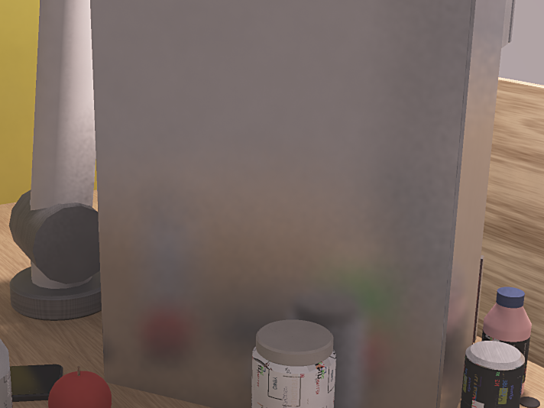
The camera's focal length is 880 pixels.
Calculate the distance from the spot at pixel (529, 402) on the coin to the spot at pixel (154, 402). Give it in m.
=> 0.417m.
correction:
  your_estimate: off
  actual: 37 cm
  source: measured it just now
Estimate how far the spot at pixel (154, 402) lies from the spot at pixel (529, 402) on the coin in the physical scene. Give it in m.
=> 0.37m.
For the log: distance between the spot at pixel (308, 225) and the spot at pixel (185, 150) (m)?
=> 0.13m.
